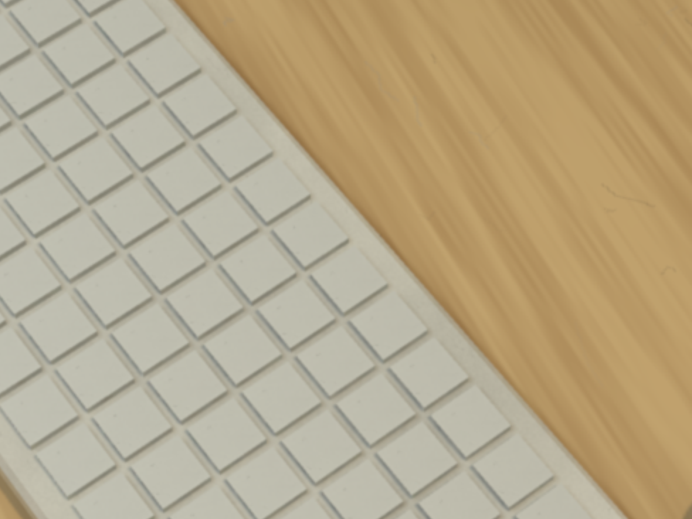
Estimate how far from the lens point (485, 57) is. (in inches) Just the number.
27

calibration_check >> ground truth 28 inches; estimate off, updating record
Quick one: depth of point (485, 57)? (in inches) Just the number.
28

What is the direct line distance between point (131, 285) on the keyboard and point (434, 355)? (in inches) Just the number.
3.7

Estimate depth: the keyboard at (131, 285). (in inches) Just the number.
25.6

